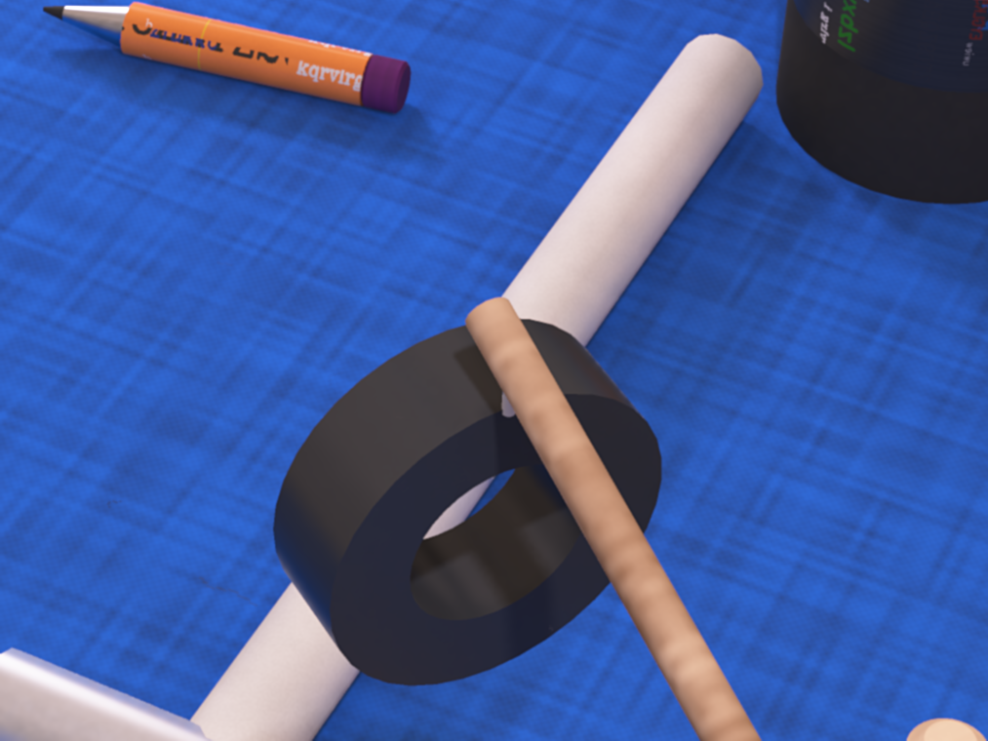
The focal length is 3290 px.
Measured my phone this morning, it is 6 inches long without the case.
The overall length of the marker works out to 4 inches.
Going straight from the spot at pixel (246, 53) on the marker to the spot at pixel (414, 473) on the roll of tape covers 18 inches.
